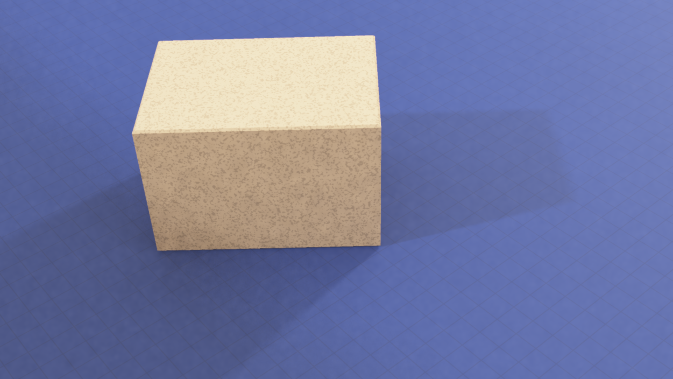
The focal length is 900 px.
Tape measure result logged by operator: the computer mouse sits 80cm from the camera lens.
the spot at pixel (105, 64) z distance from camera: 44cm
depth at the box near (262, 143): 30.5cm
